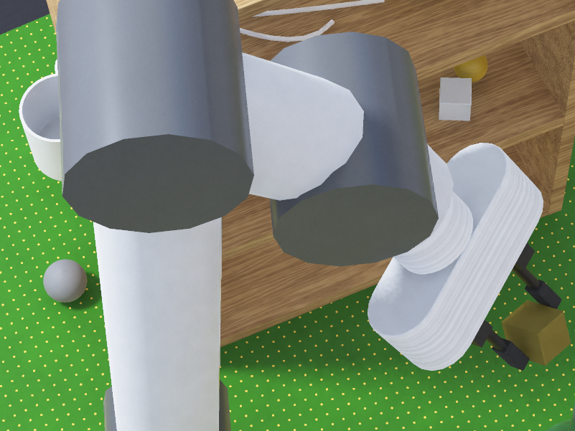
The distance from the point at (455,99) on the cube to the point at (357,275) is 9 inches.
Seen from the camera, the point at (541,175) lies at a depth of 69 inches.
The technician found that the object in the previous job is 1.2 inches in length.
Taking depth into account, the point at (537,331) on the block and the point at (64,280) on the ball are 23 inches apart.
